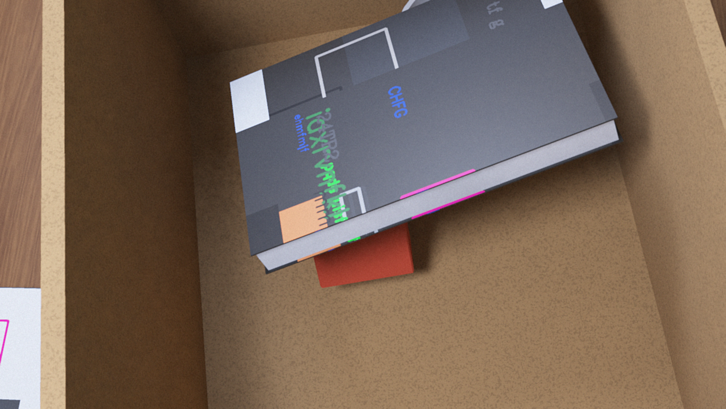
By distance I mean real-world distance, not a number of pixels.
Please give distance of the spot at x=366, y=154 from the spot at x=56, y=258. About 18 cm.
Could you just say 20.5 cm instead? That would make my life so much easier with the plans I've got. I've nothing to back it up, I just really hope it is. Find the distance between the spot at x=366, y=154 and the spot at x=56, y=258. About 18 cm.
